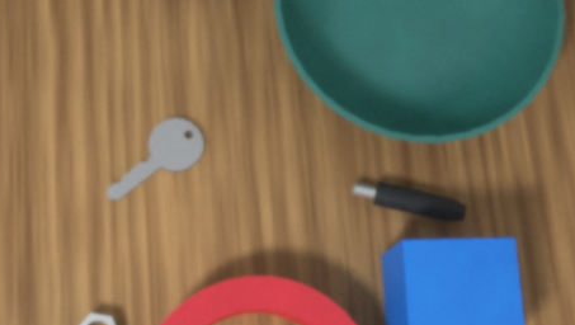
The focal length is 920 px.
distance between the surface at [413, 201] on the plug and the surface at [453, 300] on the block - 6.1 cm
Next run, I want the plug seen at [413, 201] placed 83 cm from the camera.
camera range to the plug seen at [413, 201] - 42.2 cm
